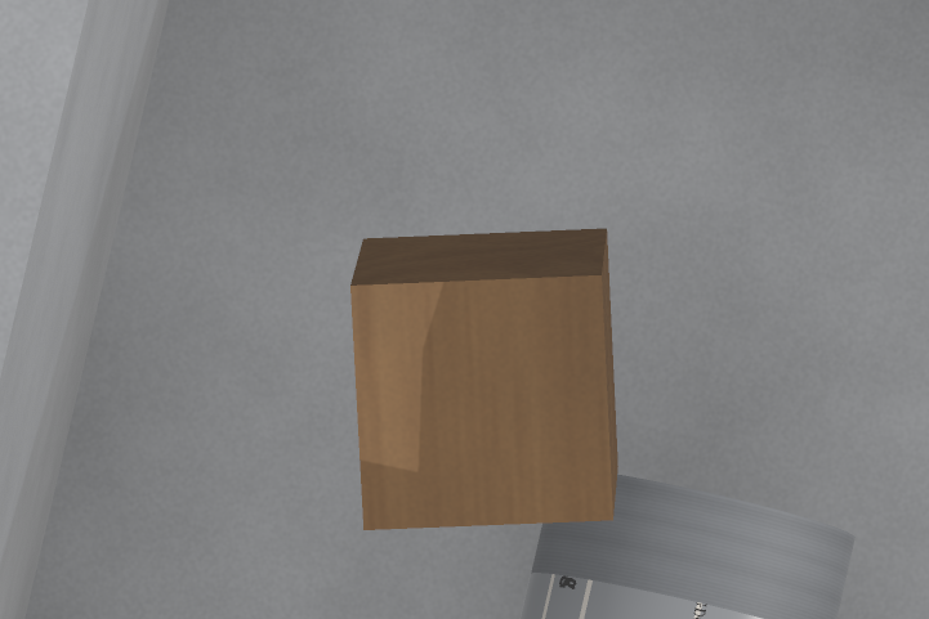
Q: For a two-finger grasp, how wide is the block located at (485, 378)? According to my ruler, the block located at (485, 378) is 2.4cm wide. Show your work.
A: Actual span ≈ 2.4 cm (as stated)
No estimate is needed, so the answer is 2.4 cm.
